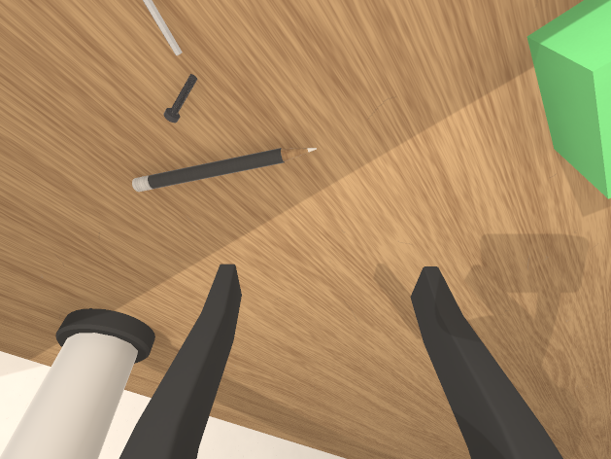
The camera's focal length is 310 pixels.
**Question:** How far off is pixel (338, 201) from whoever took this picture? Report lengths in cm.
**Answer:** 21.6 centimetres

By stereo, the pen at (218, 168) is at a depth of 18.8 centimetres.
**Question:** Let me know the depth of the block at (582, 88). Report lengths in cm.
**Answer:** 12.5 centimetres

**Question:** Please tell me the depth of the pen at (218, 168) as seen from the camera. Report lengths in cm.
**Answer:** 18.8 centimetres

